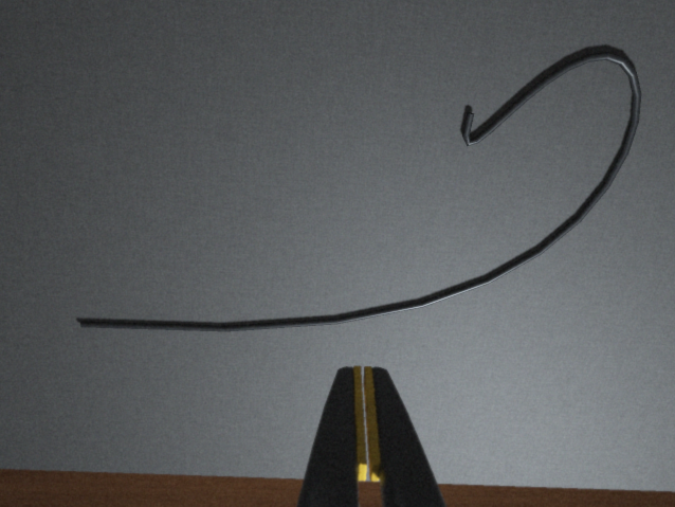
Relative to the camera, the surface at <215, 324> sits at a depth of 308 mm.
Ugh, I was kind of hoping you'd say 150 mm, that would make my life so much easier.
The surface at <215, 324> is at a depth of 308 mm.
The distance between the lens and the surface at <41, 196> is 265 mm.
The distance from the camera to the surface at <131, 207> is 270 mm.
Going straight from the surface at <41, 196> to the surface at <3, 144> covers 32 mm.
